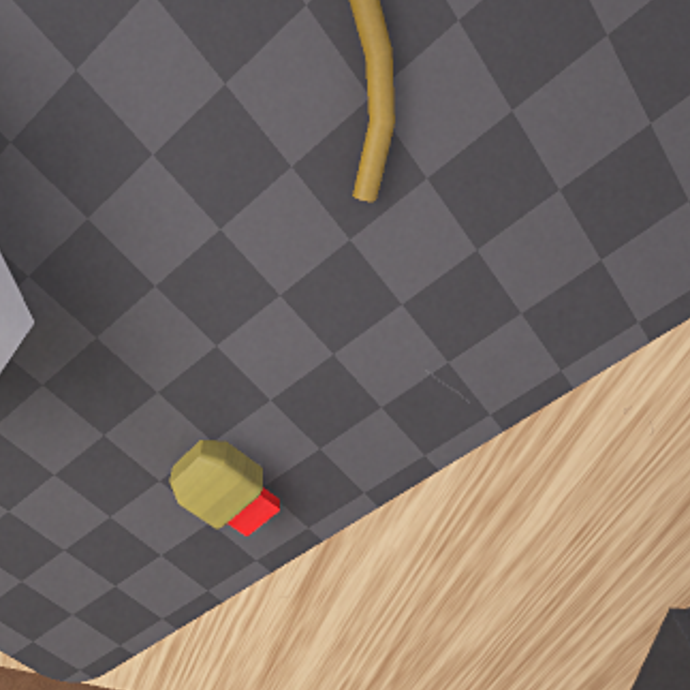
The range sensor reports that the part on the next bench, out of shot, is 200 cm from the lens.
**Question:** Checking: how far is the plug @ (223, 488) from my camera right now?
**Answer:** ~18.2 cm

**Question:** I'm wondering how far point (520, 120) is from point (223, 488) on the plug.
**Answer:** ~11.6 cm

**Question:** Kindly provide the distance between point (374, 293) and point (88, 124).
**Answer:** ~7.7 cm

